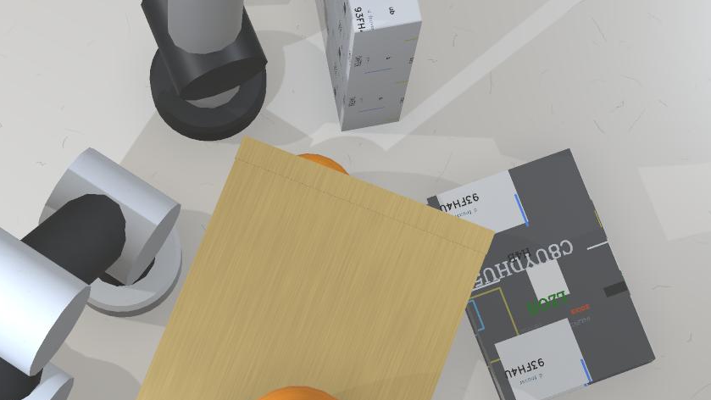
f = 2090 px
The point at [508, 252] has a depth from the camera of 6 feet.
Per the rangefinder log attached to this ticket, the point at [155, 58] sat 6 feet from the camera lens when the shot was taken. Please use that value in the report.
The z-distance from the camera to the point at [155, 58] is 6 feet.
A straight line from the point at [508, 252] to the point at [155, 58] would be 1 foot long.
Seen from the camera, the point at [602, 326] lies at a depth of 6 feet.
